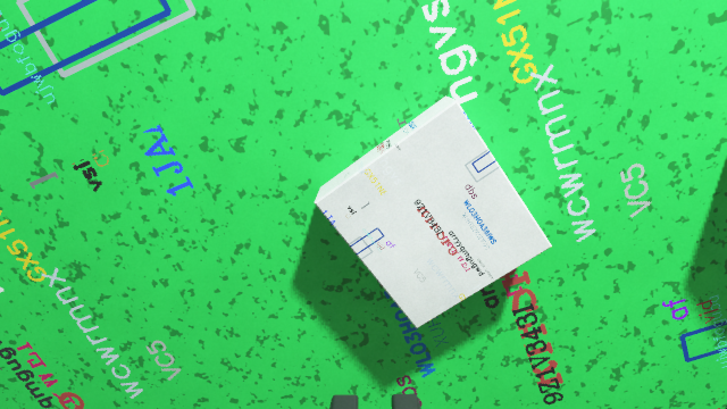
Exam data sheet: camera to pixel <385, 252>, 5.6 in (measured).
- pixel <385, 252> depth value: 5.6 in
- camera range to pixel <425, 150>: 5.2 in
